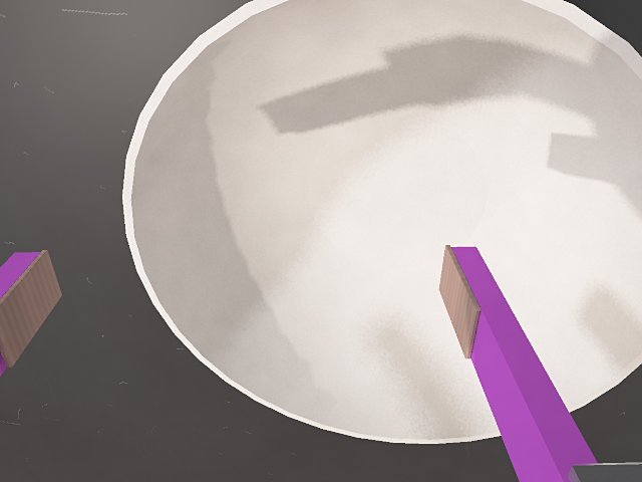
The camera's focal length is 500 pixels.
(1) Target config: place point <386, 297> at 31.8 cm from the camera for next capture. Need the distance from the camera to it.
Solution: About 23.5 cm.
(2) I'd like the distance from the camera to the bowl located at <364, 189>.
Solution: About 20.8 cm.
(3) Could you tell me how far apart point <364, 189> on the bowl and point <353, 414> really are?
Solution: About 9.9 cm.
